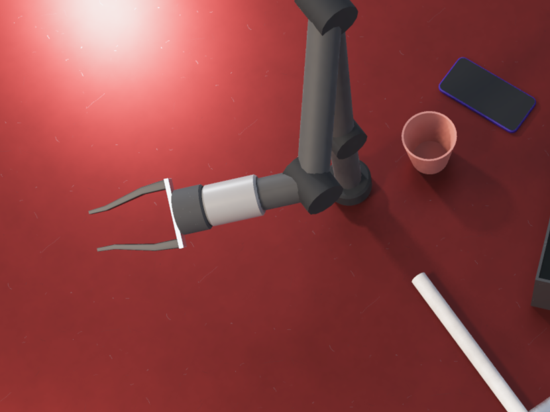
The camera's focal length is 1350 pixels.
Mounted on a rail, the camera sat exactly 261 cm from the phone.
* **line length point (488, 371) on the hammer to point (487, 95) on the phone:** 56 cm.
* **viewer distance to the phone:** 261 cm.
